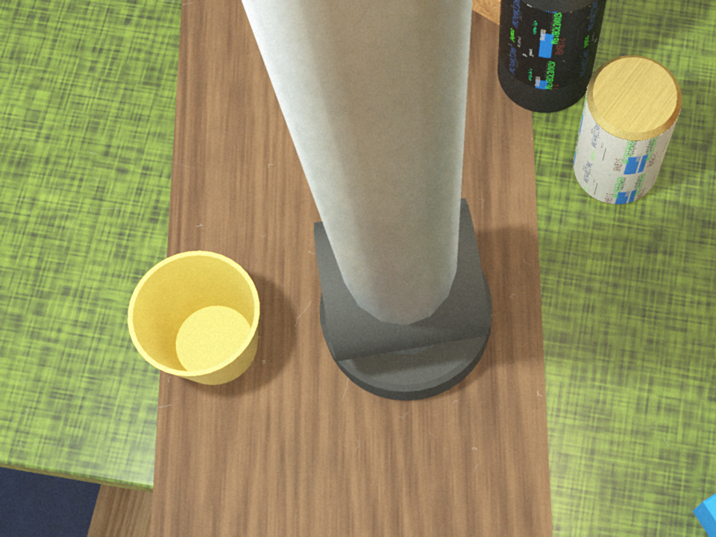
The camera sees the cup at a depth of 91.8 centimeters.
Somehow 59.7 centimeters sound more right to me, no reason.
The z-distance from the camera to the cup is 91.8 centimeters.
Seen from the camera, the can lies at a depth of 84.4 centimeters.
